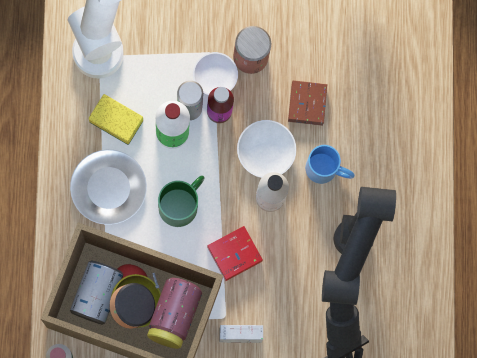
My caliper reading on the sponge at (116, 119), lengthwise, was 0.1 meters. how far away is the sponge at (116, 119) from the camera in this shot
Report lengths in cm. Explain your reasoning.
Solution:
Physical size = 10.0 cm, as given
Edge pixels: (95, 107), (136, 131)
Size in pixels = √((136 − 95)² + (131 − 107)²) = 48 px
Focal length ≈ 1640 px
Depth = focal length × physical size / size in pixels = 1640 × 10.0 / 48 = 341.7 cm
